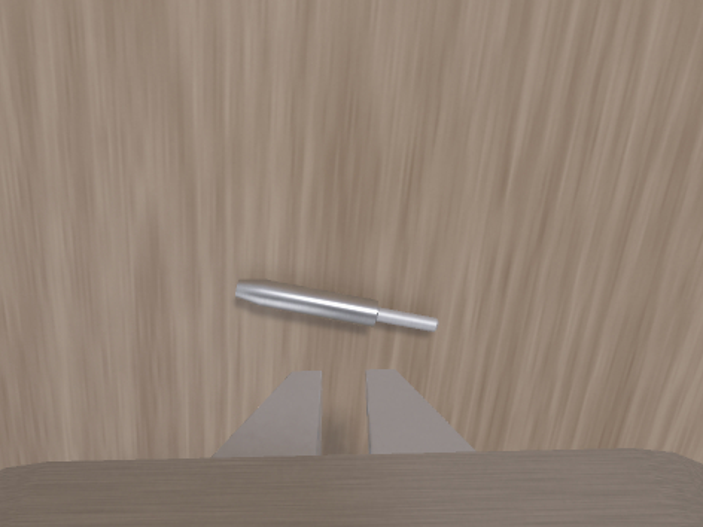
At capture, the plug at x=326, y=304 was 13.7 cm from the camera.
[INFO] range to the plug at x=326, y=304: 13.7 cm
